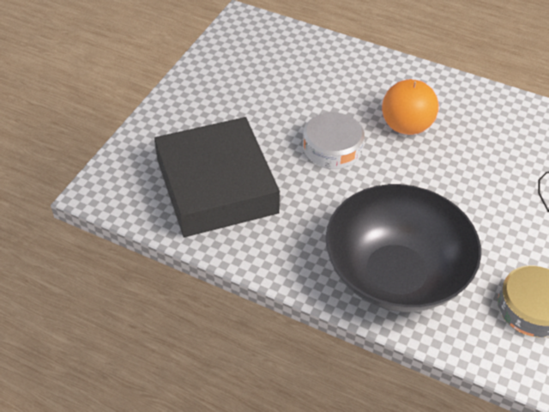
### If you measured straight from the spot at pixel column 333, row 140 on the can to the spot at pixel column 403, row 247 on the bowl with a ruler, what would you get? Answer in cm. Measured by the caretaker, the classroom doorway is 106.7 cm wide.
18.4 cm

